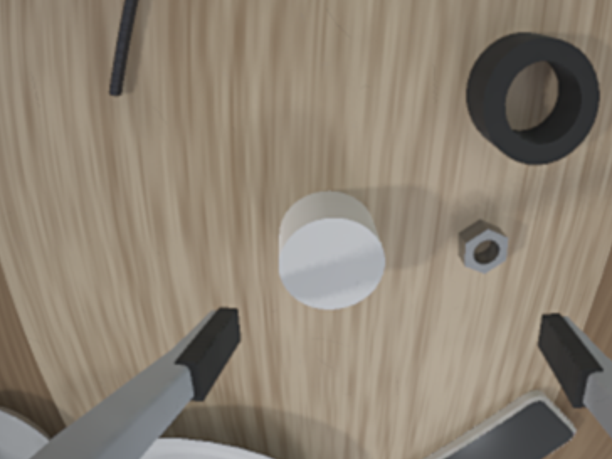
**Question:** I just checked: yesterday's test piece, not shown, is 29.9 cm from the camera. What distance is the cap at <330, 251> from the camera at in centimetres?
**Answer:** 17.6cm

